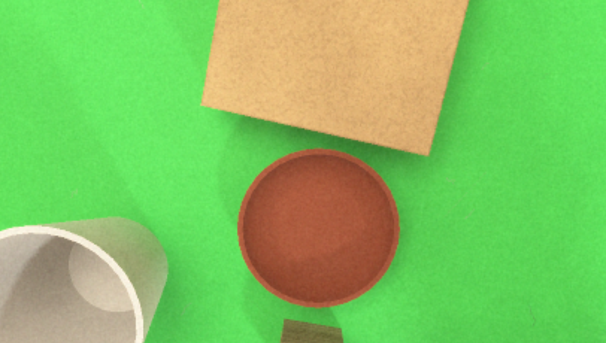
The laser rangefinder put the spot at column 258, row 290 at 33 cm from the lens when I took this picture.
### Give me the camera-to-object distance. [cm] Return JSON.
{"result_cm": 33}

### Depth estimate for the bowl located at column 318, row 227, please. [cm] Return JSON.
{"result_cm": 32.2}

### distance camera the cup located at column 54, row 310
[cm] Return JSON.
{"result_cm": 30.2}

